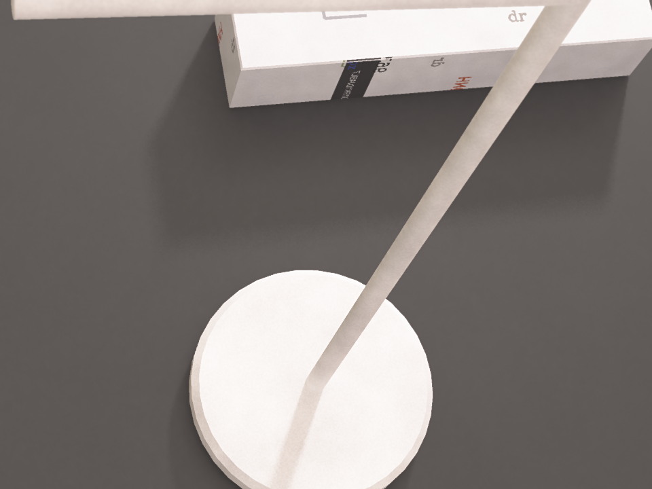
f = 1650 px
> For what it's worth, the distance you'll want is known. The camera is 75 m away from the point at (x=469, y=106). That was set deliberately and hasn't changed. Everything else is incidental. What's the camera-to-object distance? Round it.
That 75 m doesn't fit this picture. I'd estimate 75 cm.
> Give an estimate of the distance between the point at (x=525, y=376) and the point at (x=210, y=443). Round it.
14 cm.
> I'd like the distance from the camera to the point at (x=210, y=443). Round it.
67 cm.
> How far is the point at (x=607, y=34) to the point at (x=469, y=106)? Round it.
7 cm.
